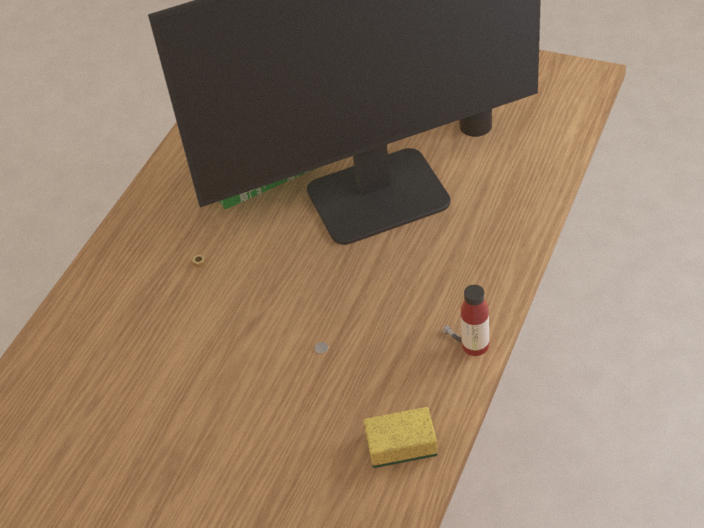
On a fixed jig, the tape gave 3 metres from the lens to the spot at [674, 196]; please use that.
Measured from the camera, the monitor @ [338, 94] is 1.92 metres away.
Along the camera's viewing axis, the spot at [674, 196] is 3 metres out.
